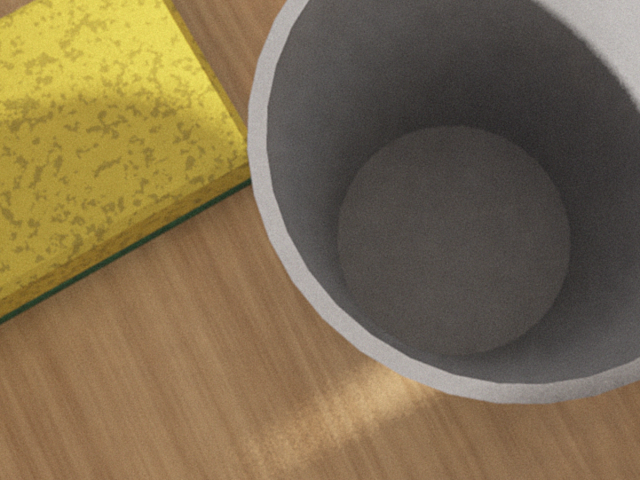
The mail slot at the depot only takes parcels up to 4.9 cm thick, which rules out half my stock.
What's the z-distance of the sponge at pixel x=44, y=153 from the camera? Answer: It's 27.1 cm away.
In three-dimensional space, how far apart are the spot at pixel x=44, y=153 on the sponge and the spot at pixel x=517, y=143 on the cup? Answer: Roughly 10.9 cm.
